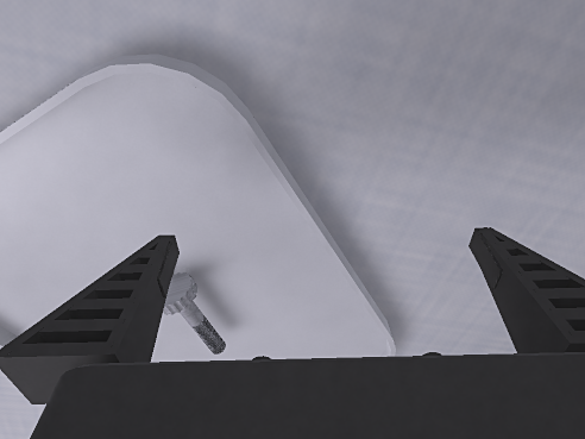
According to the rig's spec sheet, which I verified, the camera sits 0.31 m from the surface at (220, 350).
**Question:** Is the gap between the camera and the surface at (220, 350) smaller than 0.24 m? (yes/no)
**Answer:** no

